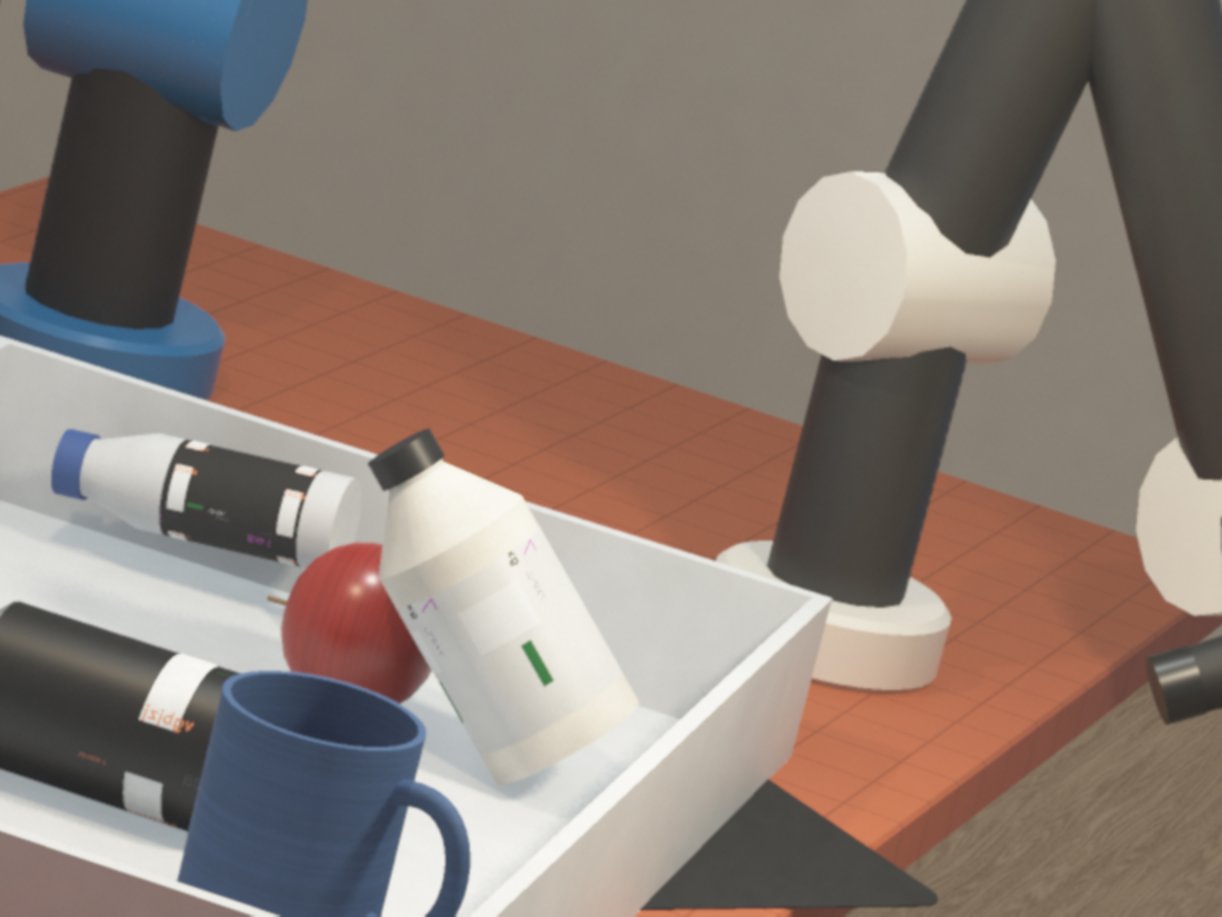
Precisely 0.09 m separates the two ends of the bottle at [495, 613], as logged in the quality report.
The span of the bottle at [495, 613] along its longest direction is 0.09 m.
